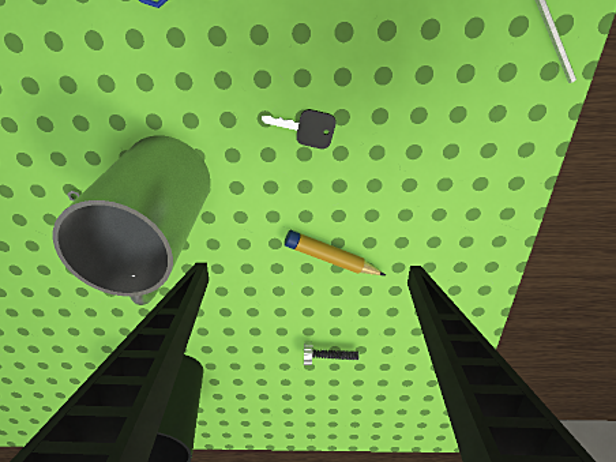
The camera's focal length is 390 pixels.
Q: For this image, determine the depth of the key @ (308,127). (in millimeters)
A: 292
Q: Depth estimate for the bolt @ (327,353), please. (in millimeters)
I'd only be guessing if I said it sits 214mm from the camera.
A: 409
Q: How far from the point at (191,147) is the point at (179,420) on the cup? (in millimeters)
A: 254
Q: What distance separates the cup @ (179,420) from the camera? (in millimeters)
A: 368
